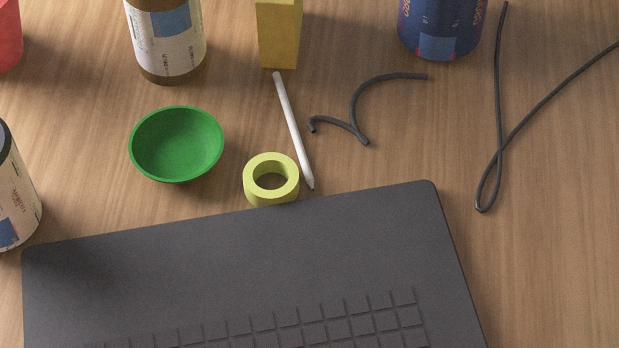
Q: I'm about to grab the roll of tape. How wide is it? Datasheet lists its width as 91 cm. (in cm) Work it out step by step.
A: 91 cm can't be right, so I'll go by the picture.
Distance from the camera: about 83.5 cm
Endpoints: (243, 183), (298, 173)
Size in pixels = sqrt((298 - 243)^2 + (183 - 173)^2) = 56 px
Focal length: about 970 px
Real size = distance from the camera * size in pixels / focal length = 83.5 * 56 / 970 = 4.8 cm
